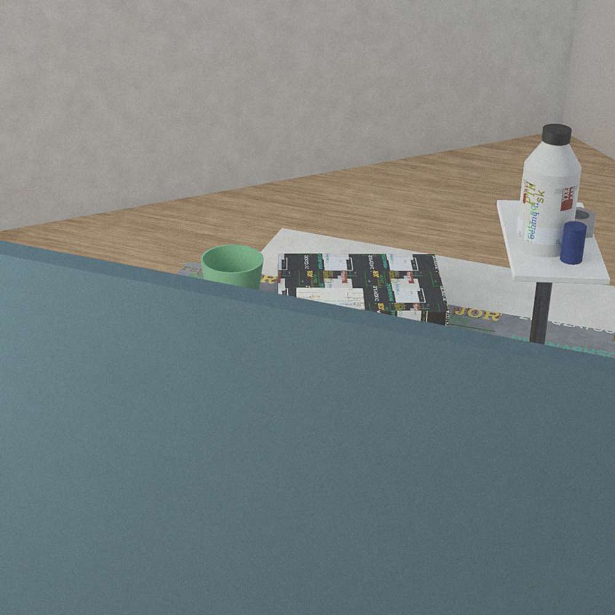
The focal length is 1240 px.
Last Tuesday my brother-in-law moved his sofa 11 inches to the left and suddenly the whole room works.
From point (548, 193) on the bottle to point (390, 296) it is 14 inches.
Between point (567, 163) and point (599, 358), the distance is 21 inches.
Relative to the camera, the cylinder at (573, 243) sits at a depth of 52 inches.
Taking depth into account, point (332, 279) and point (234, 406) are 30 inches apart.
